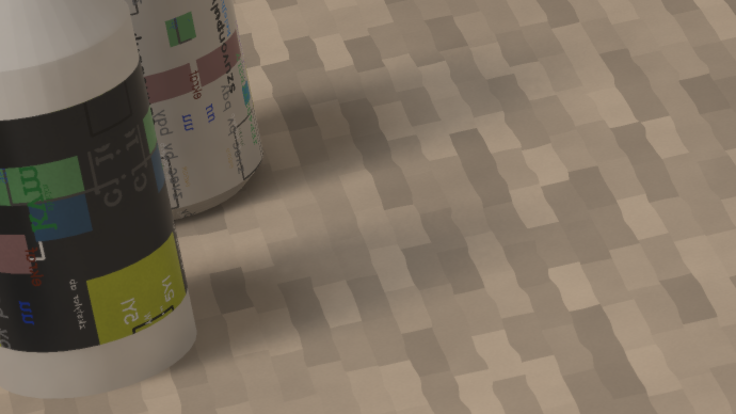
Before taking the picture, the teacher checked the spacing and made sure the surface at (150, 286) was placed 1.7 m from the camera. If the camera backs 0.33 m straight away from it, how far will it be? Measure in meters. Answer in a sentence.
That comes to 2.03 m.

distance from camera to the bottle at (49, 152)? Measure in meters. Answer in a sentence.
That's 1.66 m.

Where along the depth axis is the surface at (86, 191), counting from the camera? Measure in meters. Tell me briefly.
1.67 m from the camera.

